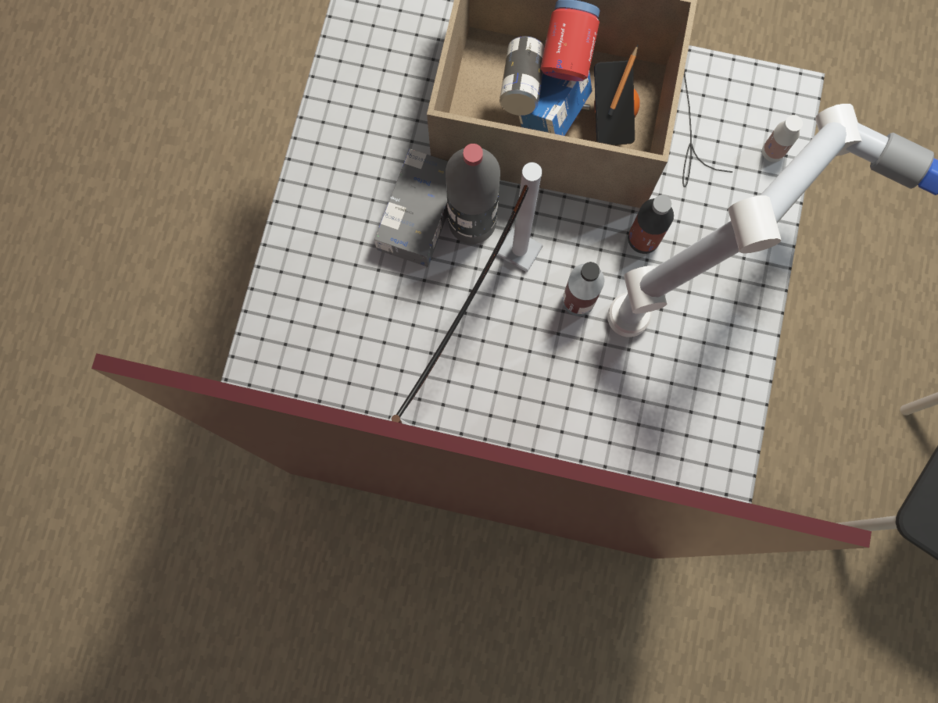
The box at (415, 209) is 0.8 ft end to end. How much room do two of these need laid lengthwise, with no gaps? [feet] 1.6
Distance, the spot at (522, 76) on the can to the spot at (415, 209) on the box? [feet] 1.2
